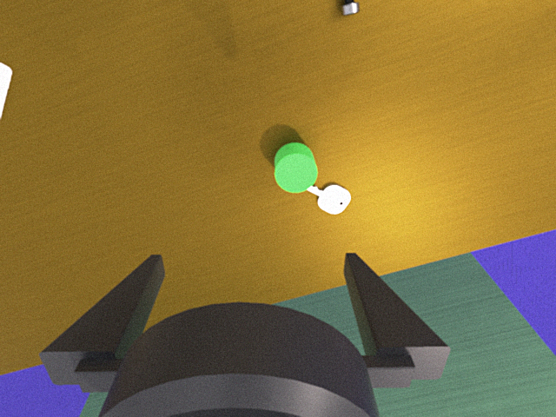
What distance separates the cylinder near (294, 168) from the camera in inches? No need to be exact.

approx. 11 inches

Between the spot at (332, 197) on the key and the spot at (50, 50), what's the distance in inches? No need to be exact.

approx. 10 inches

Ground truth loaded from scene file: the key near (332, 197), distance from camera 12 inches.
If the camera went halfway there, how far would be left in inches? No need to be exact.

6 inches

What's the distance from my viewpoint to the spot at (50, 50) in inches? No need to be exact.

approx. 10 inches

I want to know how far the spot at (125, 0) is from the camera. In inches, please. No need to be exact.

approx. 9 inches

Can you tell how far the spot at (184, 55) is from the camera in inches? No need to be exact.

approx. 10 inches

